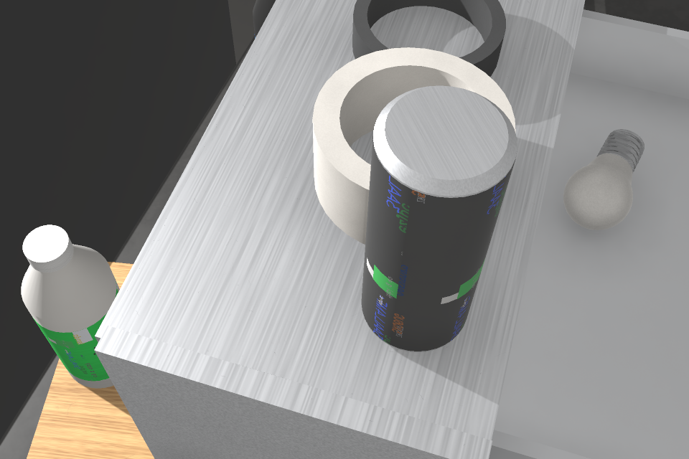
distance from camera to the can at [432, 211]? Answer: about 28.9 cm
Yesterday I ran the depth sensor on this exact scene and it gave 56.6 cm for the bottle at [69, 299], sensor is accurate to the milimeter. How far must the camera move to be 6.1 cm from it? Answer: 50.5 cm
